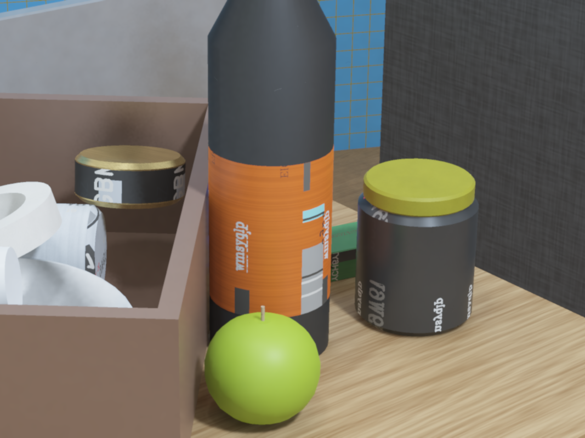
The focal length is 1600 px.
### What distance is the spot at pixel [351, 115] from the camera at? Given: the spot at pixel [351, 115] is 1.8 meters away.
1.8 meters

